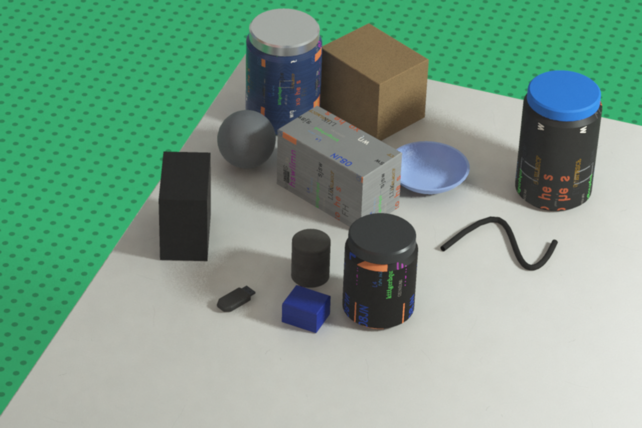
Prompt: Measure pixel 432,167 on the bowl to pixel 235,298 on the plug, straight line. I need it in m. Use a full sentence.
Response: The direct distance between pixel 432,167 on the bowl and pixel 235,298 on the plug works out to 0.33 meters.

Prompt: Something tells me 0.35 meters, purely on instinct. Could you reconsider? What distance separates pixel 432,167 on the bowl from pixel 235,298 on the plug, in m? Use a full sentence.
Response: Between pixel 432,167 on the bowl and pixel 235,298 on the plug, the distance is 0.33 meters.

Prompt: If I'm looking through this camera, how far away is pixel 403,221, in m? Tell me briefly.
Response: The depth of pixel 403,221 is 2.32 meters.

